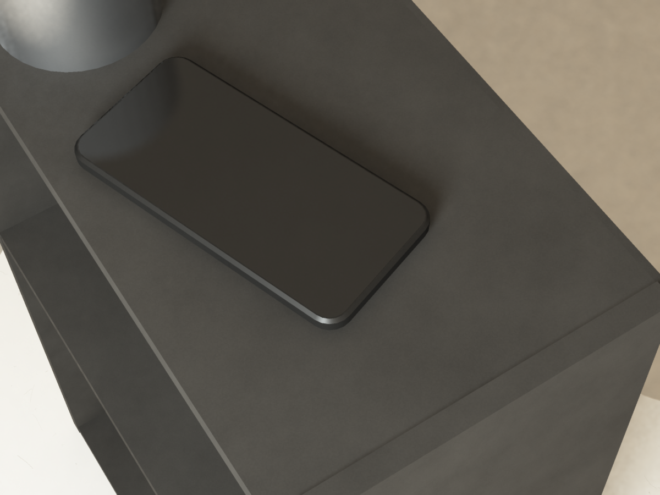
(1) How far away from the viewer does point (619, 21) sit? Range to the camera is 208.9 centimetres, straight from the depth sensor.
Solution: 208.9 centimetres
